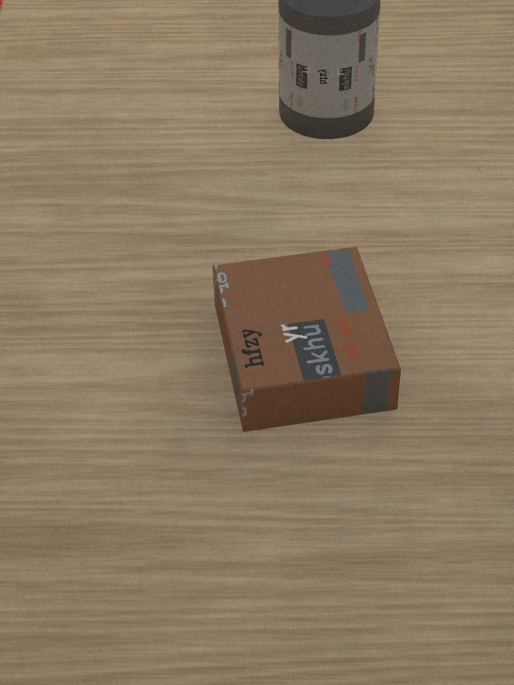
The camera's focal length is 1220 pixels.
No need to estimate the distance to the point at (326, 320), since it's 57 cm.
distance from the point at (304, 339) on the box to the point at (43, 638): 17.8 cm
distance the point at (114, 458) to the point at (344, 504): 10.6 cm
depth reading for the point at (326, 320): 57 cm
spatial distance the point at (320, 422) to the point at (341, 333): 4.2 cm
